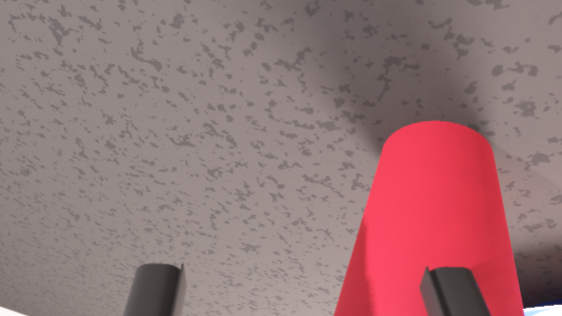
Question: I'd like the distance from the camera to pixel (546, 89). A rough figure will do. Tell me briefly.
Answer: Roughly 0.18m from the viewpoint.

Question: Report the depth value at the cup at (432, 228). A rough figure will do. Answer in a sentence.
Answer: That's 0.16m.

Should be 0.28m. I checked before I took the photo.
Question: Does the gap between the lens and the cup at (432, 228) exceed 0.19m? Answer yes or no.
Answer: Yes.

